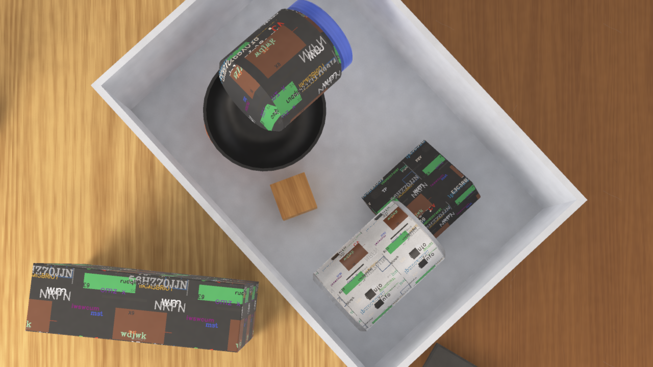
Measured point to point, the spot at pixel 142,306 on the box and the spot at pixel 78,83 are 33.5 cm apart.
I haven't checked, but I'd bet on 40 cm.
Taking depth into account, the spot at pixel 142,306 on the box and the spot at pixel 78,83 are 33.5 cm apart.
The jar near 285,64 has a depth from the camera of 104.5 cm.
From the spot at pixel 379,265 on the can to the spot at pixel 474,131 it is 21.6 cm.
